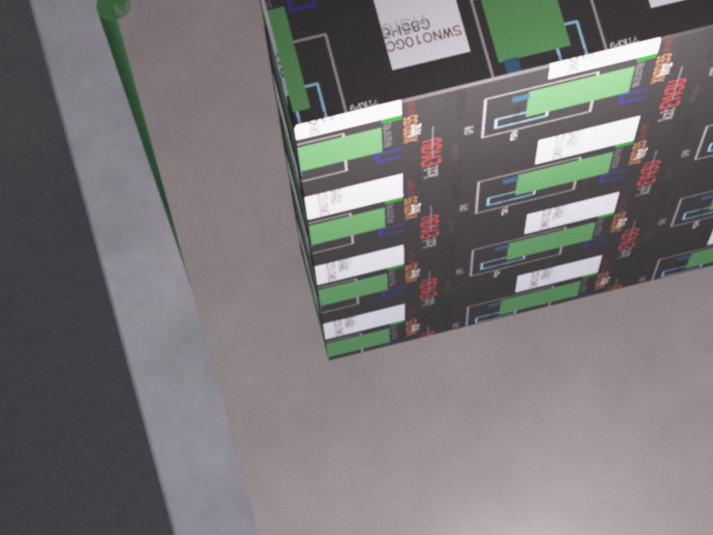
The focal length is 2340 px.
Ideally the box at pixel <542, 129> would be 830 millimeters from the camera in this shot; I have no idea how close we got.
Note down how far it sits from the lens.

It's about 803 millimeters away.

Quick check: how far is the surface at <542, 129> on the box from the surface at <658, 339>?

Close to 256 millimeters.

